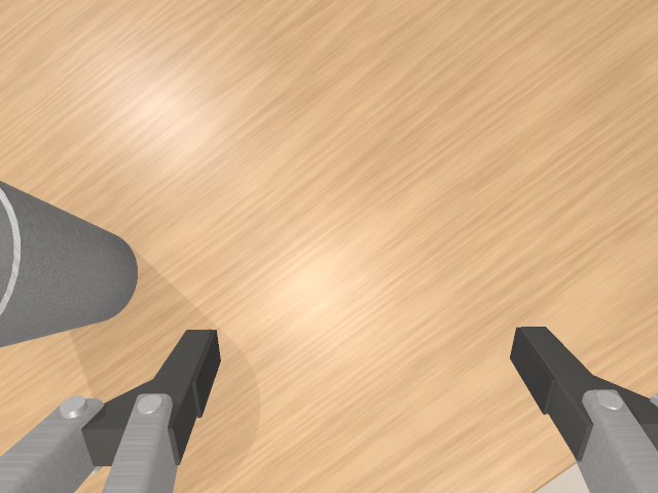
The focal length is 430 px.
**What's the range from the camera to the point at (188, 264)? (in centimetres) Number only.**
27.6

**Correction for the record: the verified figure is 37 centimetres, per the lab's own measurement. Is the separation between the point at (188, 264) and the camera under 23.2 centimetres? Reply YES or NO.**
NO

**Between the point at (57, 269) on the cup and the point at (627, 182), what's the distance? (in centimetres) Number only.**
40.5

